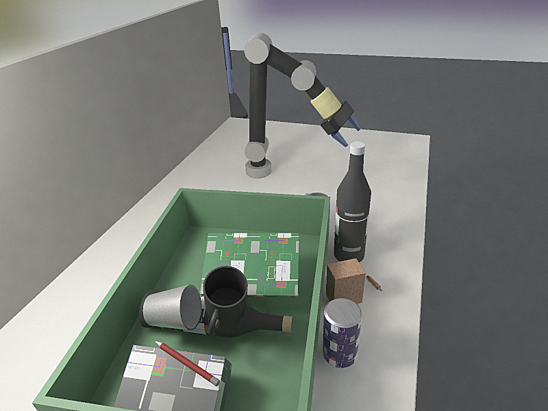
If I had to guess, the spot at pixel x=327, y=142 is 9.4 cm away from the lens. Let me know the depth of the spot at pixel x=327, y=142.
154.1 cm.
